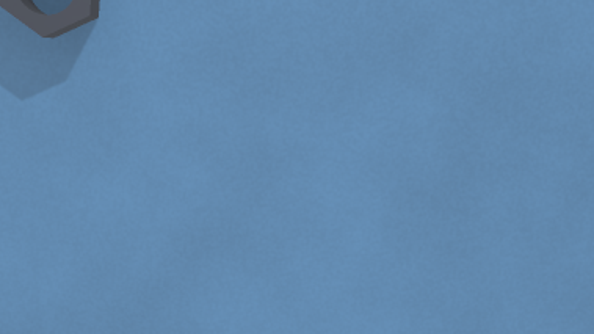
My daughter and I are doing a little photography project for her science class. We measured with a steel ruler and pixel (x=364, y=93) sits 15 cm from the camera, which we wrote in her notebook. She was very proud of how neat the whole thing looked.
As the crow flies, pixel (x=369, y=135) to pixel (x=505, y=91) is 3 cm.
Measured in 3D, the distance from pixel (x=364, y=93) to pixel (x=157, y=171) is 4 cm.
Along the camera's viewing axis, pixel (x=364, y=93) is 15 cm out.
